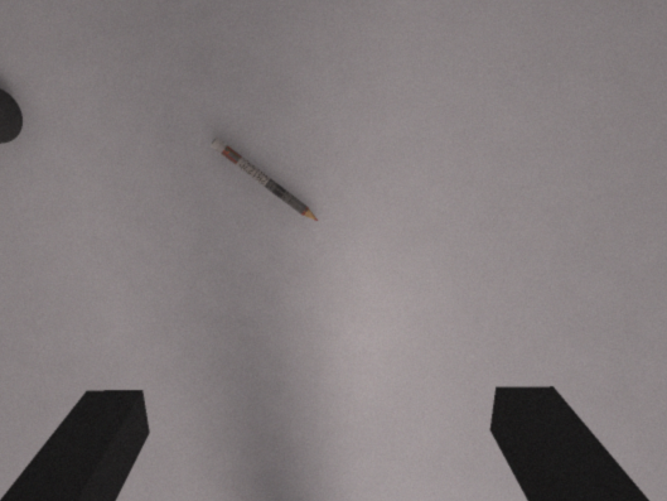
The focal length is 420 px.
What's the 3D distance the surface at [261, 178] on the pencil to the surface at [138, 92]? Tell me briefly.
Close to 10.2 centimetres.
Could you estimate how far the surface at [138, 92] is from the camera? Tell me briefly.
27.6 centimetres, roughly.
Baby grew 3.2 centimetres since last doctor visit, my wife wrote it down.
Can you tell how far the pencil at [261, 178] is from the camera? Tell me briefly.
29.3 centimetres from the camera.
